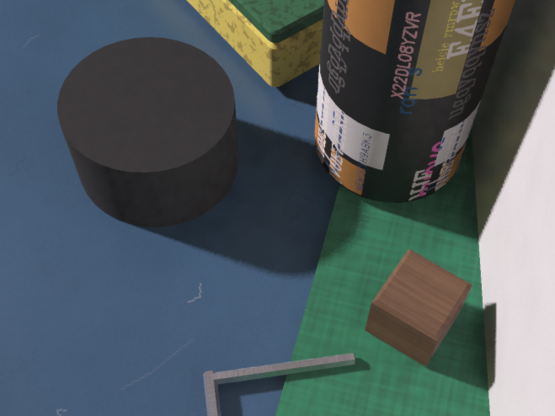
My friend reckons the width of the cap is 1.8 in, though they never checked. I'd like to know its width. The width across the cap works out to 2 in.
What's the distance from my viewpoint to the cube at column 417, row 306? The distance from the camera to the cube at column 417, row 306 is 9.3 in.
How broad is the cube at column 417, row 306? The physical width of the cube at column 417, row 306 comes out to 0.9 in.
